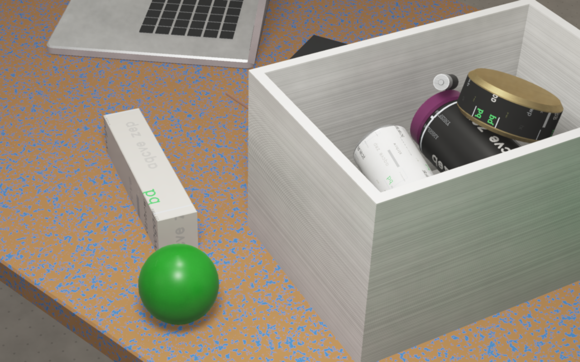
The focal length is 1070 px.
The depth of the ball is 84.8 cm.
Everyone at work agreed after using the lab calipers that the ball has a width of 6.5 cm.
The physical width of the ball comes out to 6.5 cm.
